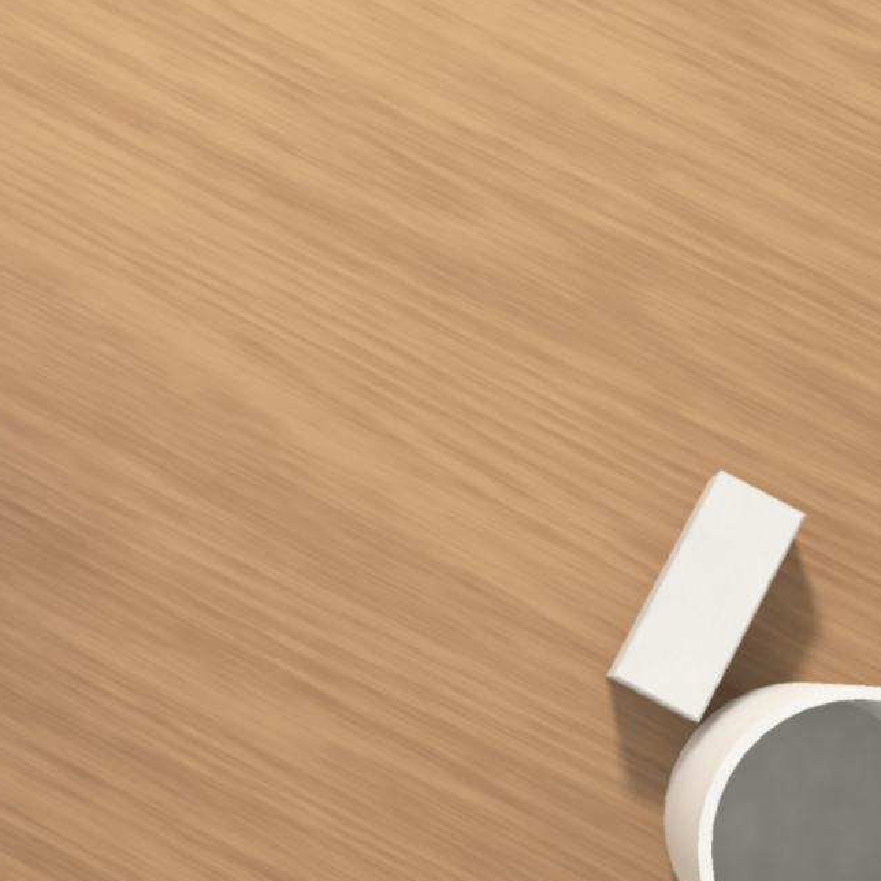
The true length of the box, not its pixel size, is 6.3cm.
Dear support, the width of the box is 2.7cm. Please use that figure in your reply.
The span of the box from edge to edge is 2.7cm.
